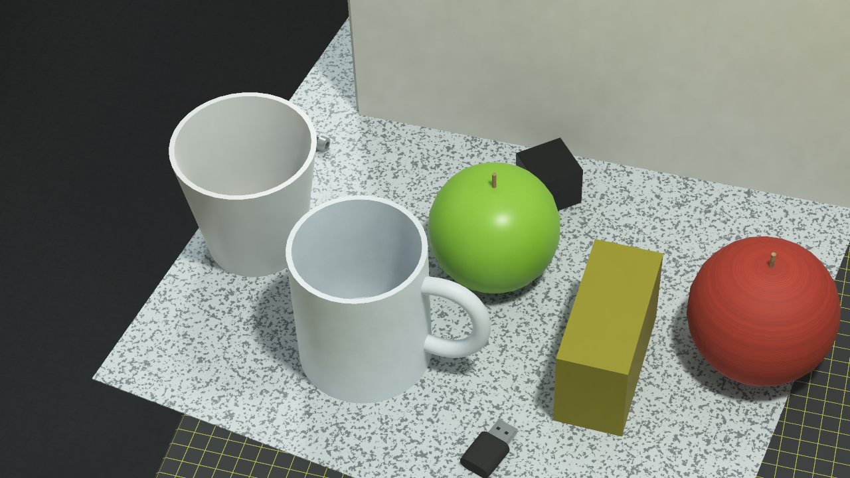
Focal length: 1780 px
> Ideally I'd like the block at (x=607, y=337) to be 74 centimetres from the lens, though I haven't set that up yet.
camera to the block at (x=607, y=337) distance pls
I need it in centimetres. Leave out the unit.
93.6
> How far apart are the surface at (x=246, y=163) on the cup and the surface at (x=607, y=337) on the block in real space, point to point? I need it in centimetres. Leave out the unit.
25.5
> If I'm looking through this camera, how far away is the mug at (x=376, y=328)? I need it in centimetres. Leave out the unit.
93.2
